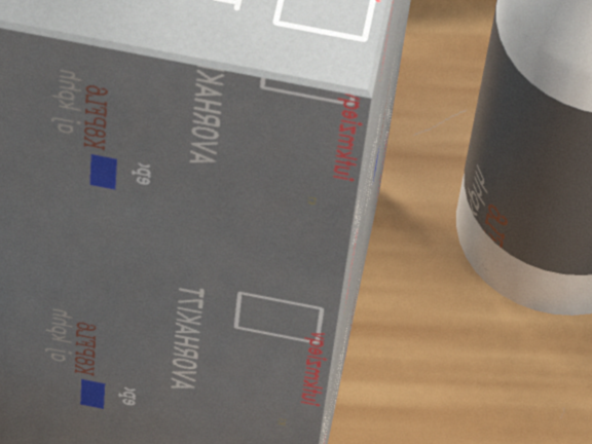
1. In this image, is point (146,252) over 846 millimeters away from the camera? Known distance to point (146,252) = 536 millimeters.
no
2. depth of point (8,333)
562 millimeters
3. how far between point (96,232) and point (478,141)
121 millimeters
